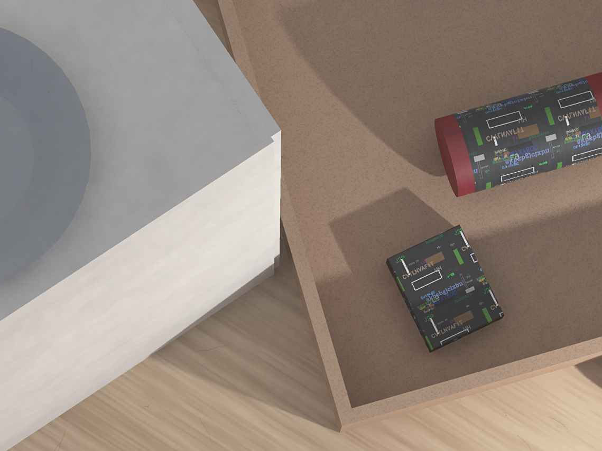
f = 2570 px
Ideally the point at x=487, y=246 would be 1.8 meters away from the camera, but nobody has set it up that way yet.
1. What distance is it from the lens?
The camera is 2.21 meters from the point at x=487, y=246.
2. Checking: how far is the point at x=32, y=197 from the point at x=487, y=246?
~0.7 meters
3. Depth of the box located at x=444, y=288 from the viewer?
Close to 2.18 meters.
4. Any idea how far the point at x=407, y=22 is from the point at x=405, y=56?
About 0.03 meters, straight-line.
